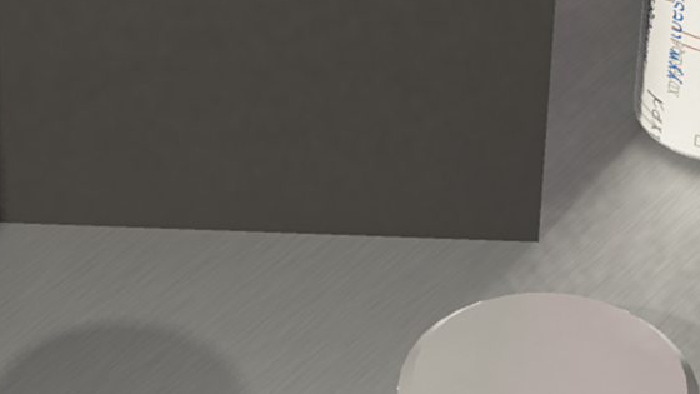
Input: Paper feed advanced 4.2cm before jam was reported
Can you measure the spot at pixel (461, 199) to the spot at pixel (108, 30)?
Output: 12.2cm.
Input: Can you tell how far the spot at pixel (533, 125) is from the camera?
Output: 109.6cm.
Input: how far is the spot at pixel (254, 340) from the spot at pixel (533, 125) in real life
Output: 10.5cm.
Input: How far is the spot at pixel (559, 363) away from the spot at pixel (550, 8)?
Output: 10.7cm.
